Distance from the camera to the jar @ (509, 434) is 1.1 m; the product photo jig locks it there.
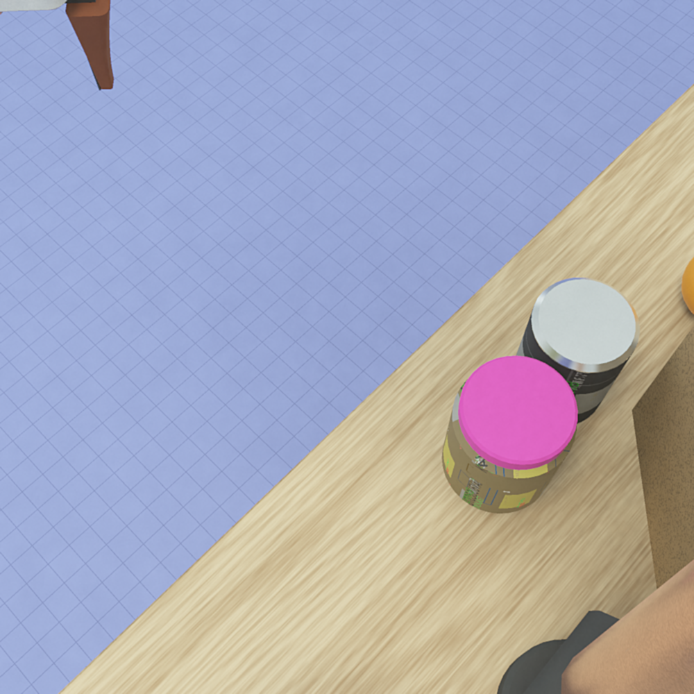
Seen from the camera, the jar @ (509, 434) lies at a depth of 1.1 m.
